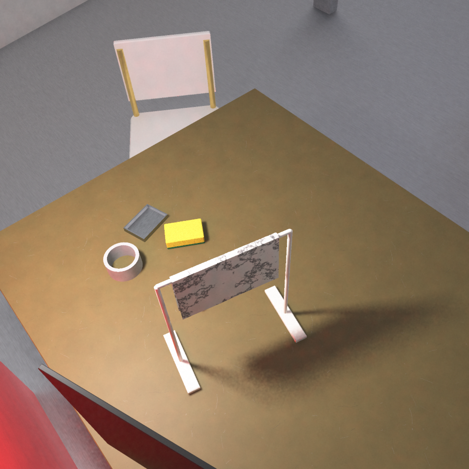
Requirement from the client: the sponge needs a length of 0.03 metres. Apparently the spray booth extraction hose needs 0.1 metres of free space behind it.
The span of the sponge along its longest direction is 0.1 metres.
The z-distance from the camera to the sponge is 1.36 metres.
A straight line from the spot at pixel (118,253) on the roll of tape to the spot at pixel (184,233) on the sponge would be 0.19 metres long.
